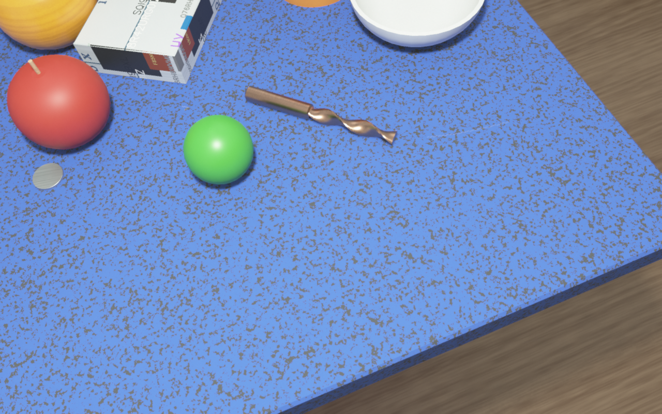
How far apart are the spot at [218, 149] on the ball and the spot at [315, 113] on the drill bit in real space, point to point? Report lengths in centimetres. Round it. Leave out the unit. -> 8
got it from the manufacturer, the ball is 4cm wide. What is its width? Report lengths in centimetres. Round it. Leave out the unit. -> 4
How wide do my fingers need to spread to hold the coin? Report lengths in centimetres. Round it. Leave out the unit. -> 2
